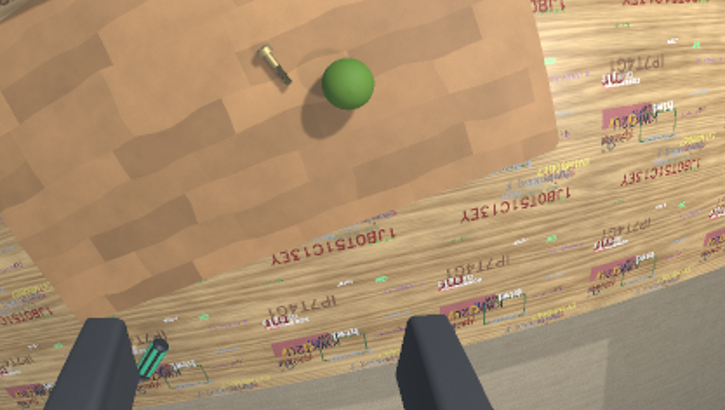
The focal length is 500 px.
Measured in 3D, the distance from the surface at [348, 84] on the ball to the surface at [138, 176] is 7.7 in.
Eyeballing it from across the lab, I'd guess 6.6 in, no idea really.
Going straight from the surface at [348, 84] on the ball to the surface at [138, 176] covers 7.7 in.
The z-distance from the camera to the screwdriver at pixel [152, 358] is 18.2 in.
